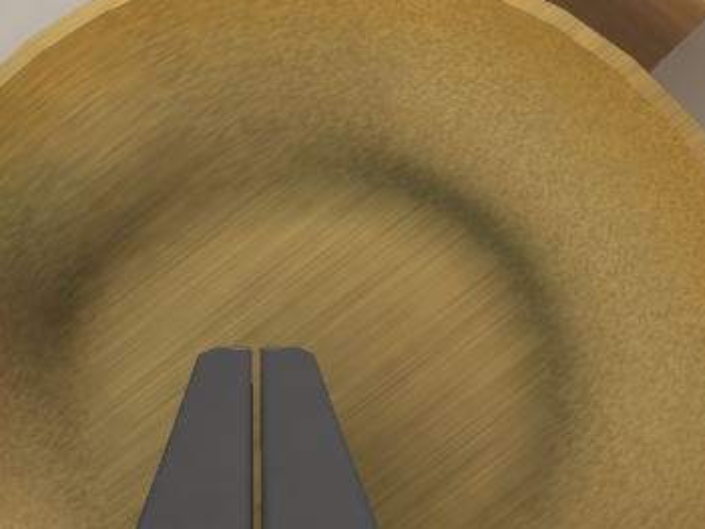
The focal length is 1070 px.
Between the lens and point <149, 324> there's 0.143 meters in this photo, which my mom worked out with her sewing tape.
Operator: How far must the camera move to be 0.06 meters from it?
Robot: 0.083 meters
